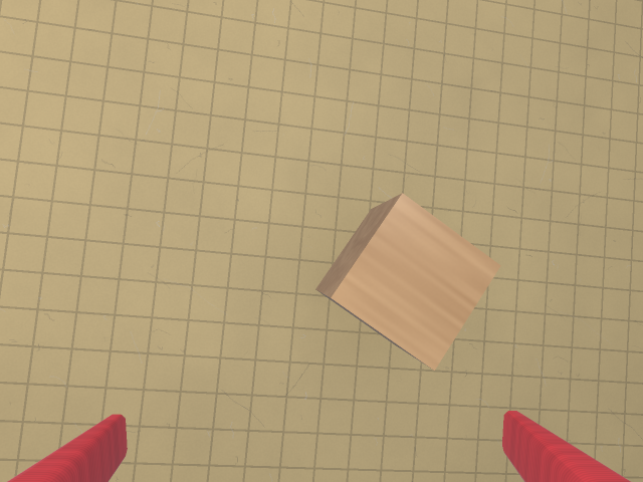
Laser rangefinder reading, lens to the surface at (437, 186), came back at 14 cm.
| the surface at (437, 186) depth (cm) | 14 |
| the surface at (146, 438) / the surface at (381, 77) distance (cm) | 13.6 |
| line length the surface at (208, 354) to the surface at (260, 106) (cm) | 8 |
